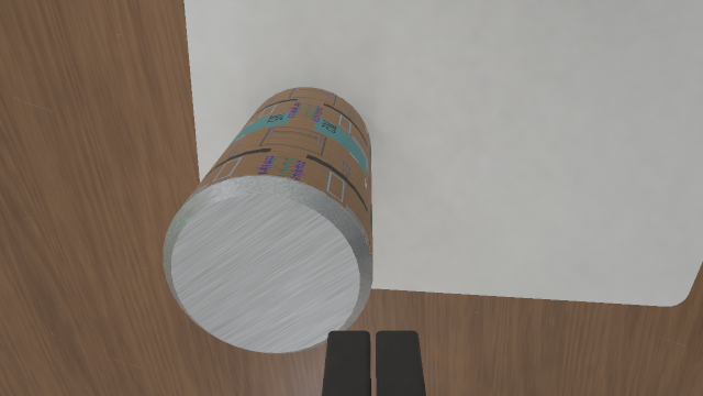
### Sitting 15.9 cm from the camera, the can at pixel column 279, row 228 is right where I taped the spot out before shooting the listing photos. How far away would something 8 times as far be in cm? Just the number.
127.2

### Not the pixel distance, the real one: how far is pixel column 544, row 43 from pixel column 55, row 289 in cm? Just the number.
35.4

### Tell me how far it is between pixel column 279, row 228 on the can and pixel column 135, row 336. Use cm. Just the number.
25.8

